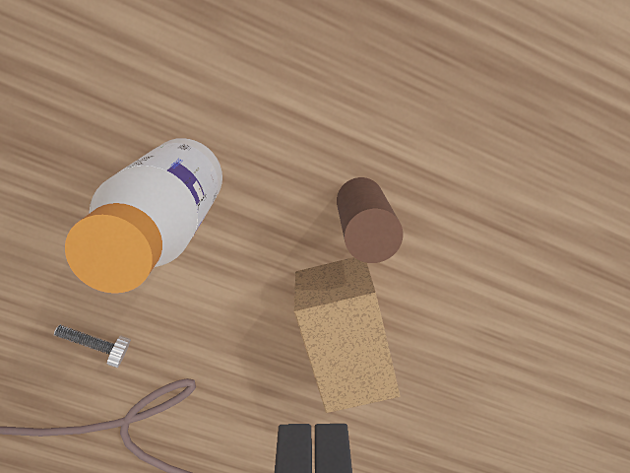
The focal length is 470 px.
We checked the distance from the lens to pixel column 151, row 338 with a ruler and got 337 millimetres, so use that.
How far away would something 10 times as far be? That would be 3370 millimetres.
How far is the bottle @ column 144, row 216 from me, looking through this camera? 185 millimetres from the camera.
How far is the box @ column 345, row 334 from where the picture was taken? The depth is 275 millimetres.
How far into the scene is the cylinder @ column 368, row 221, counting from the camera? 240 millimetres from the camera.
